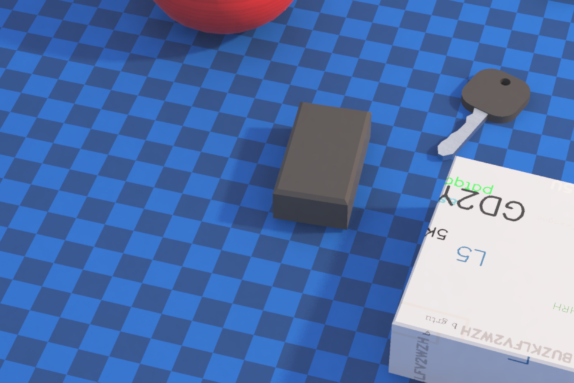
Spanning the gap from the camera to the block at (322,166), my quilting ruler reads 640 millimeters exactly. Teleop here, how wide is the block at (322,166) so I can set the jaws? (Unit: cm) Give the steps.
Distance from the camera ≈ 64.0 cm (given)
Opposite edges: (284, 155), (360, 174)
Size in the image = √((360 - 284)² + (174 - 155)²) = 78 px
Focal length ≈ 1640 px
Actual size = distance from the camera × size in the image / focal length = 64.0 × 78 / 1640 = 3.0 cm
